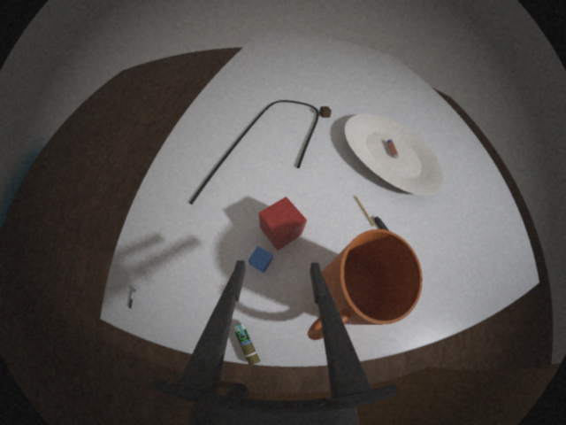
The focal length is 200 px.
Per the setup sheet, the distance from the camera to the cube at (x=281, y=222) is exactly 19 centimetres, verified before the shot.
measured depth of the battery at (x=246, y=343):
15 centimetres
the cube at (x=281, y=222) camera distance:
19 centimetres
